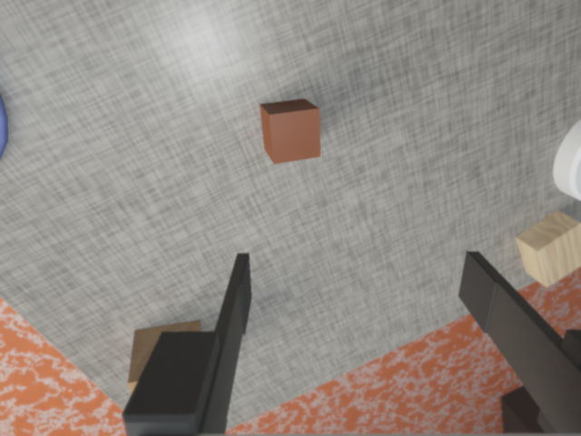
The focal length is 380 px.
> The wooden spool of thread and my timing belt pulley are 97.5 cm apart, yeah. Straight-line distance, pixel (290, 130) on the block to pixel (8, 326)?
130.3 cm
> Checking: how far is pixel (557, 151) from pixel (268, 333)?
31.2 cm
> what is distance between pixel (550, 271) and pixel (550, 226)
4.4 cm
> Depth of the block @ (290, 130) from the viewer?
23.7 cm
